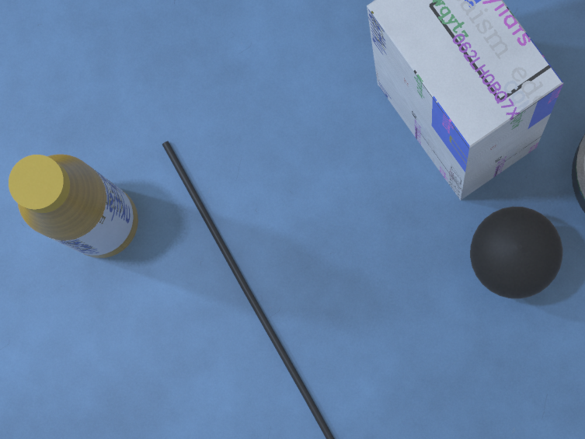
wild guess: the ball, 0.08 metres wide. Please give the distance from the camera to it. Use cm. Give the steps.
Real size ~ 5.5 cm
Edges: (470, 252), (562, 252)
Apparent size = 562 - 470 = 92 px
Focal length ~ 1290 px
Depth = focal length * real size / apparent size = 1290 * 5.5 / 92 = 77.1 cm
